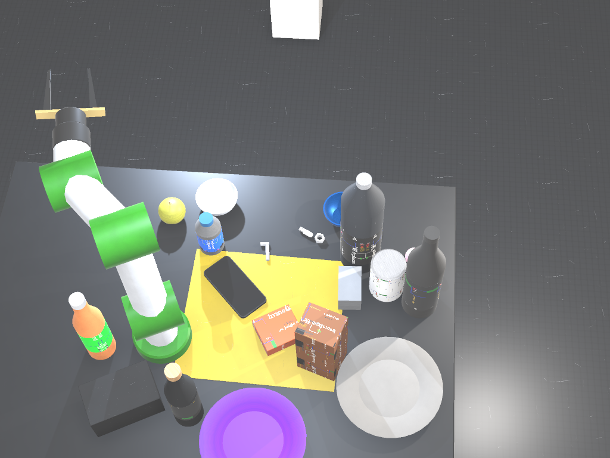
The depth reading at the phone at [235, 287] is 2 m.
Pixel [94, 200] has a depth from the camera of 1.7 m.
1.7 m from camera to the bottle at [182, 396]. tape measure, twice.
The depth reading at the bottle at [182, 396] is 1.7 m.
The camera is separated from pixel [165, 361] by 1.9 m.
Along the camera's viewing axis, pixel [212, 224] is 1.9 m out.
